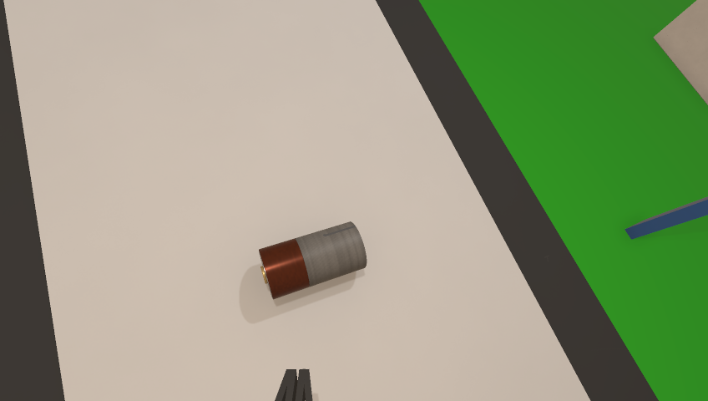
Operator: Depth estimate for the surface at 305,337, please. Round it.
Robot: 0.19m, roughly.
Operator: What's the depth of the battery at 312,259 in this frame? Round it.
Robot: Approximately 0.18m.
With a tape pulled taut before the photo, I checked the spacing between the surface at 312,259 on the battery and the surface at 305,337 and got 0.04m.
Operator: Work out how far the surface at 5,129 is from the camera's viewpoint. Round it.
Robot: The depth is 0.19m.
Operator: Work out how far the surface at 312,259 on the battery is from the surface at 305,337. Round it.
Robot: It comes to 0.04m.
